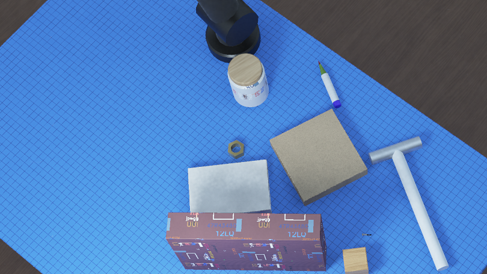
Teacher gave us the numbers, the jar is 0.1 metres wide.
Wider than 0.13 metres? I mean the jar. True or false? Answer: false
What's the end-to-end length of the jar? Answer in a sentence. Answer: The overall length of the jar works out to 0.16 metres.
